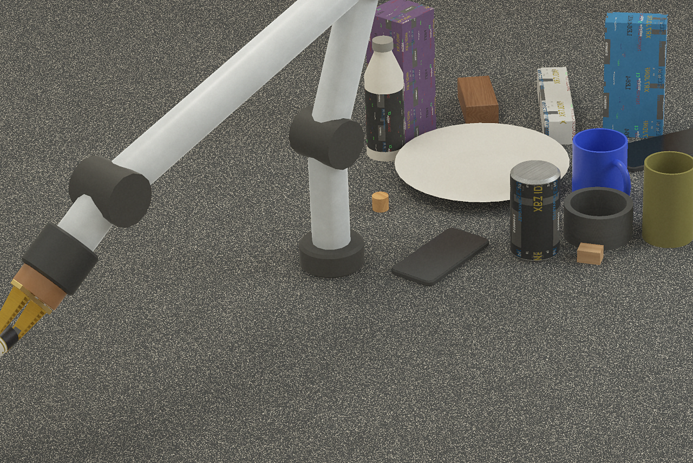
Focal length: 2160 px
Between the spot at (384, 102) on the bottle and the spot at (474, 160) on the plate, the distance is 16 cm.
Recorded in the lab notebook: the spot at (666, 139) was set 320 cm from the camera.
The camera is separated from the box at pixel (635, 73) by 318 cm.
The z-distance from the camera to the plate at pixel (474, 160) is 317 cm.
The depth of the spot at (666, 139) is 320 cm.
